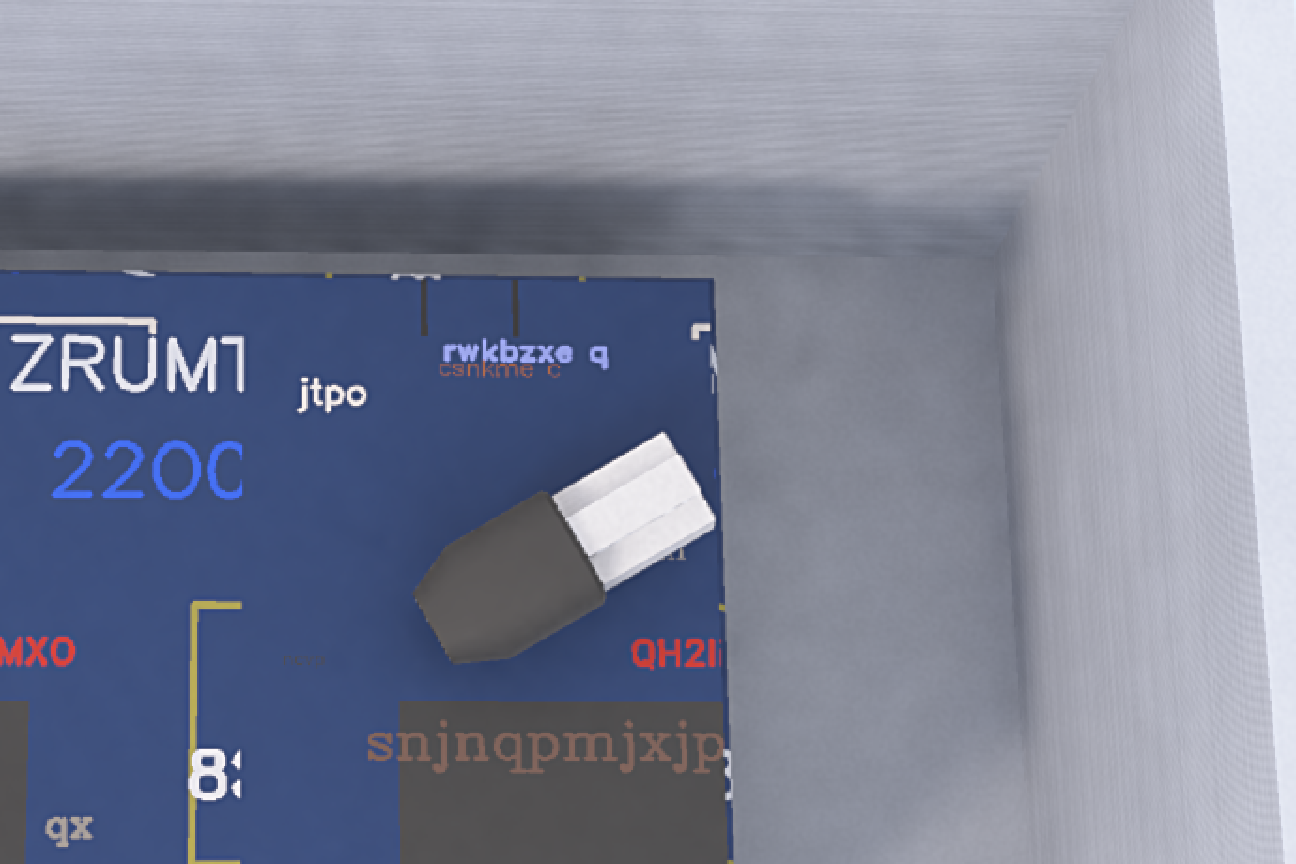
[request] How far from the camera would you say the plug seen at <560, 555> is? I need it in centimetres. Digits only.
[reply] 45.7
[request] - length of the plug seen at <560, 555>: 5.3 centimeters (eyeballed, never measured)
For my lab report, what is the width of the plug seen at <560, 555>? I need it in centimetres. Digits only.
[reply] 1.4
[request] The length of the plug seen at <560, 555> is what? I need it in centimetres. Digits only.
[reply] 3.4
